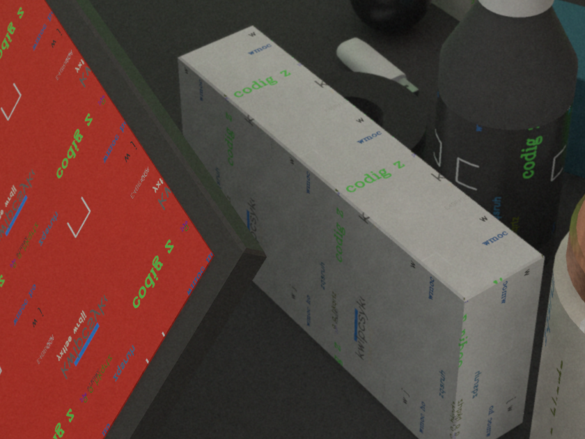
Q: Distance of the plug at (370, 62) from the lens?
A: 78.7 centimeters
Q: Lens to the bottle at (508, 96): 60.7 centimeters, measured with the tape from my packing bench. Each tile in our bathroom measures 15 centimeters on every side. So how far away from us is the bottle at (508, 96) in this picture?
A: 60.7 centimeters
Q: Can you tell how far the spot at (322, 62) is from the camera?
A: 79 centimeters
